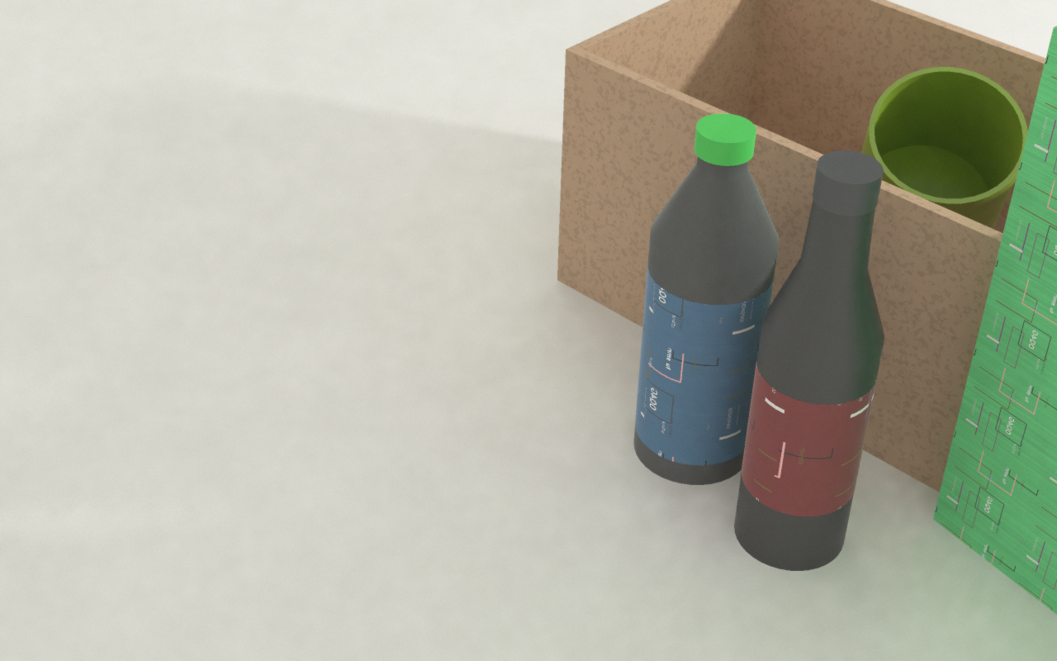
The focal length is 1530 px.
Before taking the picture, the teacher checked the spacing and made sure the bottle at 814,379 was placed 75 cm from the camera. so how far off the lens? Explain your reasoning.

Depth = 75.0 cm (from the question)
No estimate is needed, so the answer is 75.0 cm.
